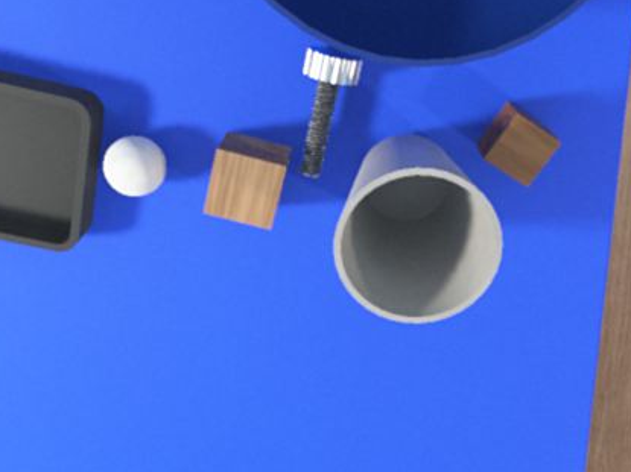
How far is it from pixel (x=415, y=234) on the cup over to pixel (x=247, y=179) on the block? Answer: About 95 mm apart.
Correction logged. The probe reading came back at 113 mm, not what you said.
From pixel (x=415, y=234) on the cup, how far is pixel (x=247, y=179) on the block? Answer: 113 mm, going by the figure you gave.
